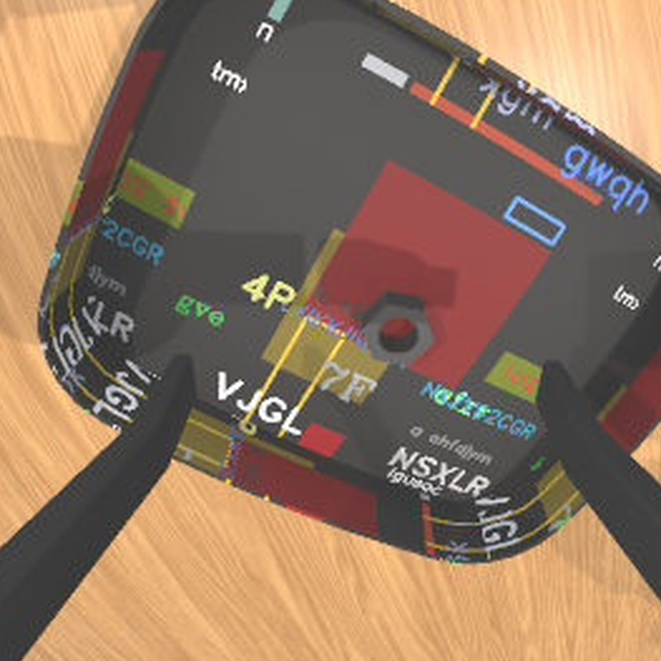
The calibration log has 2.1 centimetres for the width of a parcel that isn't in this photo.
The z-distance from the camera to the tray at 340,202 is 15.9 centimetres.
